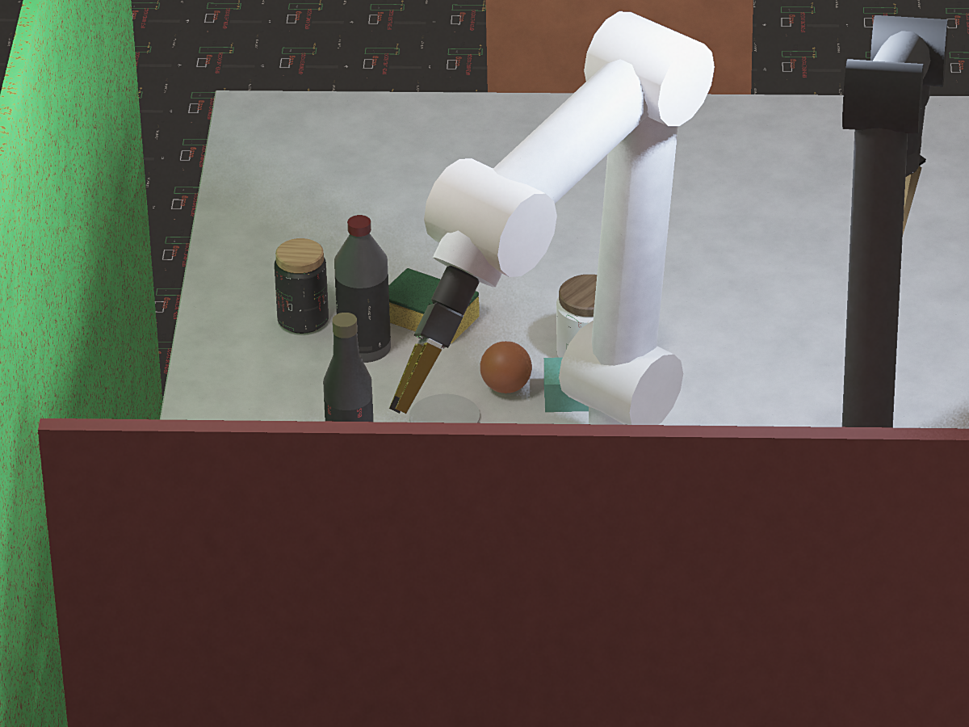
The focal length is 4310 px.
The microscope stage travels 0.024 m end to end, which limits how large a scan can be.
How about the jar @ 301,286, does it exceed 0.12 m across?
no
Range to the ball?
5.47 m
